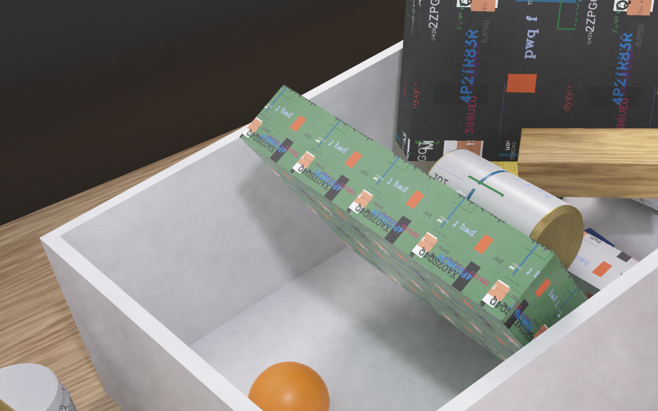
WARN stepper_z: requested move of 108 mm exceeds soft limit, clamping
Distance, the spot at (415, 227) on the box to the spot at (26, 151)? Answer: 644 mm
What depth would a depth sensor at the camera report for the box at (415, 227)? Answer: 748 mm
